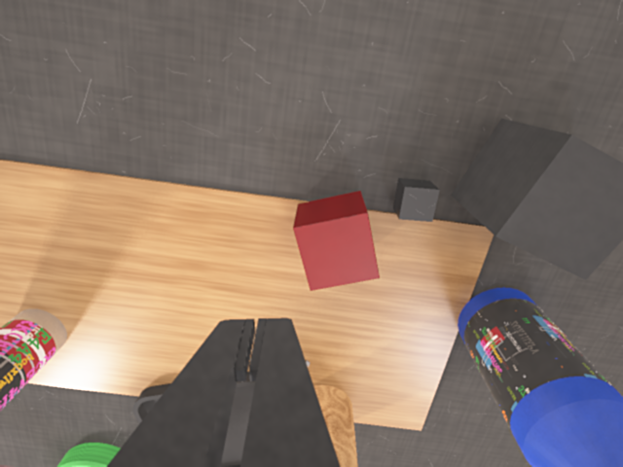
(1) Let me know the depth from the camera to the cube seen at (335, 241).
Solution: Depth: 223 mm.
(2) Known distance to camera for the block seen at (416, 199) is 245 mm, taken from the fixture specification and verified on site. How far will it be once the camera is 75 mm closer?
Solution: Going by the figure you gave, it's 170 mm.
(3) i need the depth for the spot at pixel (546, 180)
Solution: Depth: 185 mm.
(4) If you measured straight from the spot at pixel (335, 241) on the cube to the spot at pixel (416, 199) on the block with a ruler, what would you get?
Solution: I get 65 mm.
